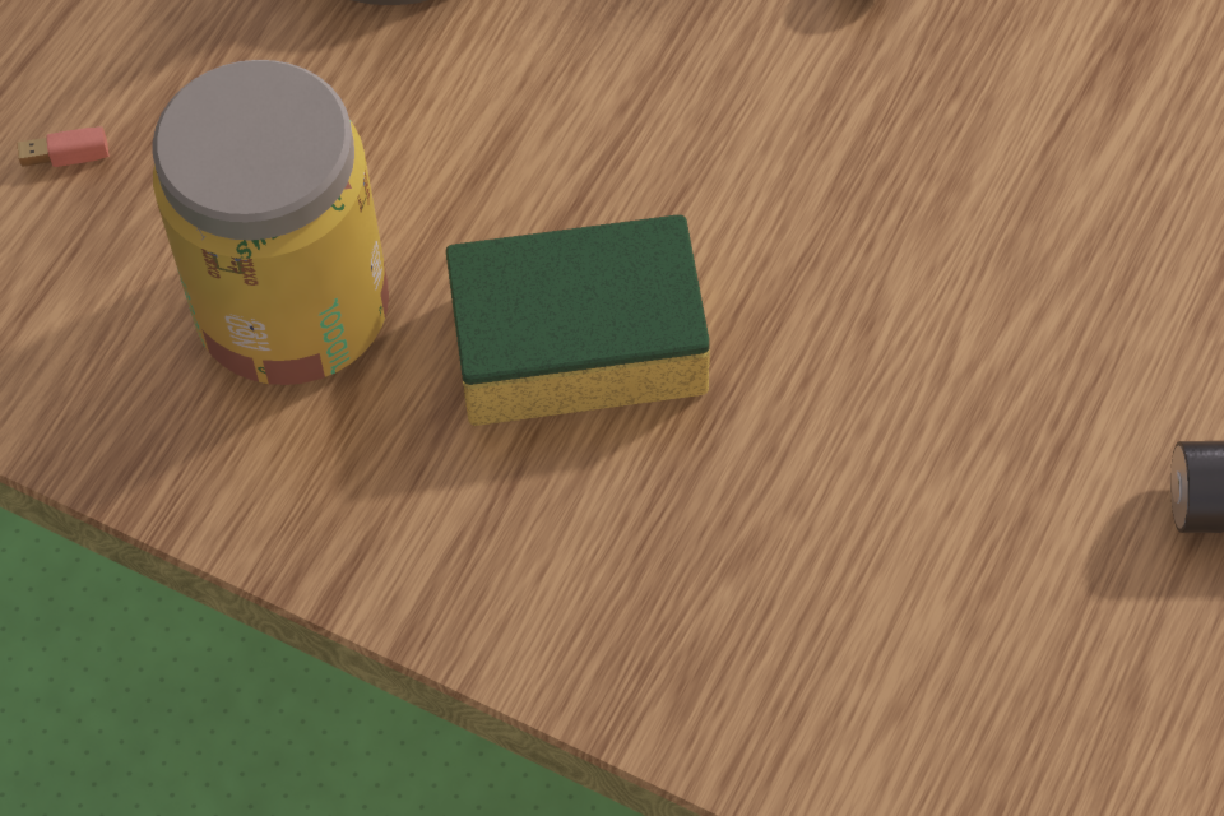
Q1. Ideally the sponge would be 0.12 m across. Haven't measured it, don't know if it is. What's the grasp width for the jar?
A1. Looks like 0.072 m.

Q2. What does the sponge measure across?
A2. 0.09 m or so.

